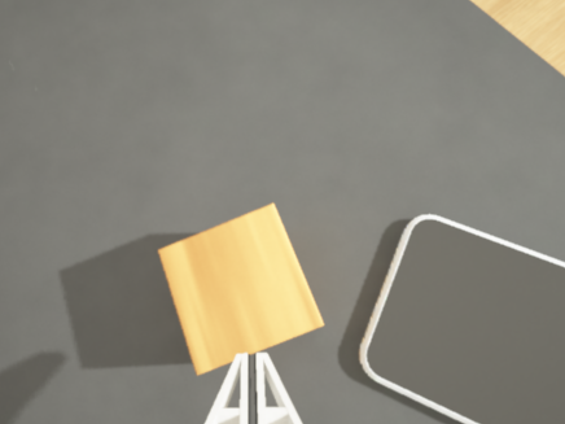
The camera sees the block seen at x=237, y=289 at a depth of 5.4 inches.
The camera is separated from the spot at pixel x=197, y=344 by 5.3 inches.
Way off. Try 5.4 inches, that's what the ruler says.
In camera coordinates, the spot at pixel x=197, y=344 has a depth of 5.4 inches.
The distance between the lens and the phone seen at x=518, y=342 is 6.6 inches.
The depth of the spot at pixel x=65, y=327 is 7.4 inches.
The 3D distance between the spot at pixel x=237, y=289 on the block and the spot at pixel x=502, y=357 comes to 4.4 inches.
